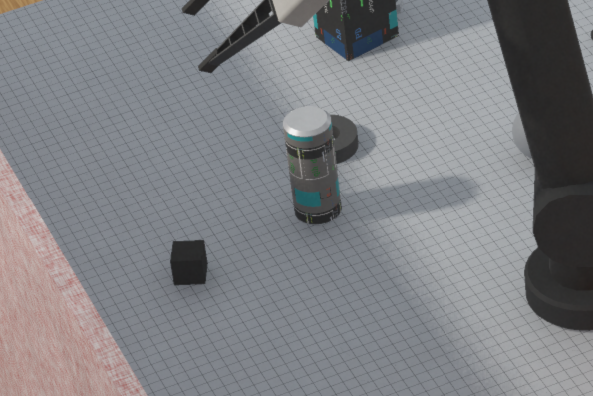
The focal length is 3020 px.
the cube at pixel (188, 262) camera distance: 328 centimeters.
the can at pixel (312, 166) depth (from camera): 330 centimeters.
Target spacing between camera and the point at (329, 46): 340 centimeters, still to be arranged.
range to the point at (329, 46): 362 centimeters.
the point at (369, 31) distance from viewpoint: 359 centimeters.
